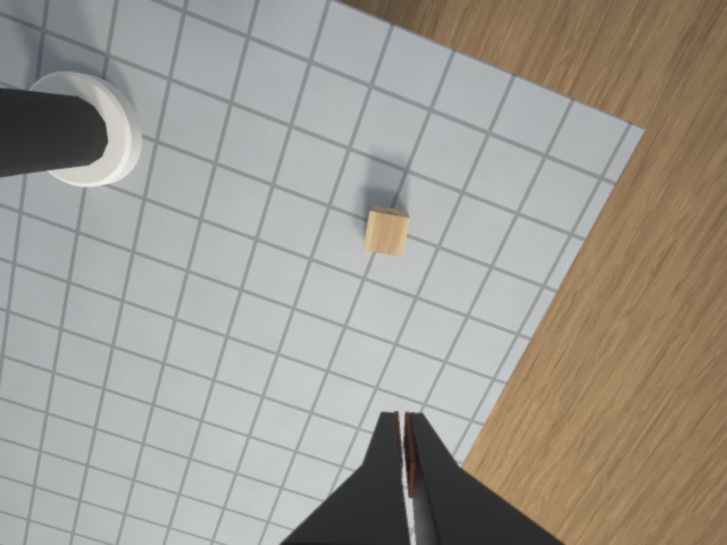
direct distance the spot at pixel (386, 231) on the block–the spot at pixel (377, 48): 0.145 m.
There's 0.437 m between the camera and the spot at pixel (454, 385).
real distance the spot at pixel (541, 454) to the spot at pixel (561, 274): 0.994 m.
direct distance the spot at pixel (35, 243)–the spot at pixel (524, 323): 0.462 m.
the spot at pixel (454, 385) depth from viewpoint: 0.437 m.
